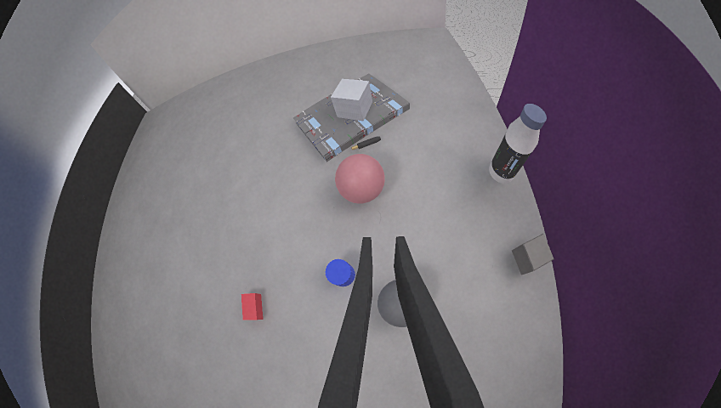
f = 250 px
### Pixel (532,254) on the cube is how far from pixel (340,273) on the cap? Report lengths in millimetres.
239 mm

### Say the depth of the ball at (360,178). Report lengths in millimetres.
296 mm

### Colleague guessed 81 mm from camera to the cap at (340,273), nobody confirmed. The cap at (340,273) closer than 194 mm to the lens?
nope

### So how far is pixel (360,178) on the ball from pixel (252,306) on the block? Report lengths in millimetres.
226 mm

